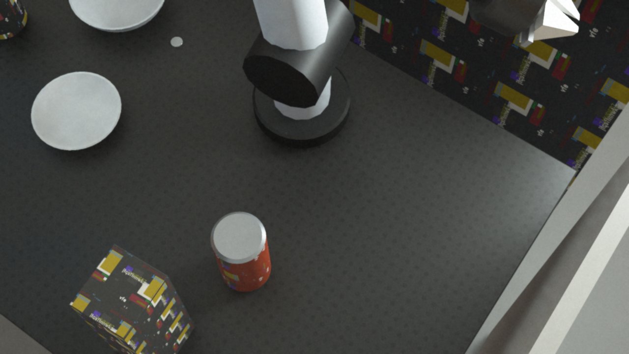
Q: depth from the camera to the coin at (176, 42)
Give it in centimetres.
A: Along the camera's viewing axis, the coin at (176, 42) is 122.6 centimeters out.
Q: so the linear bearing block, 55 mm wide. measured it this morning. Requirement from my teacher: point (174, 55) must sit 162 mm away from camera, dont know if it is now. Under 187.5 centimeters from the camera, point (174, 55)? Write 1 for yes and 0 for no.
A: 1
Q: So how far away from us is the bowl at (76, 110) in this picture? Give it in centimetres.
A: Relative to the camera, the bowl at (76, 110) sits at a depth of 117.6 centimeters.
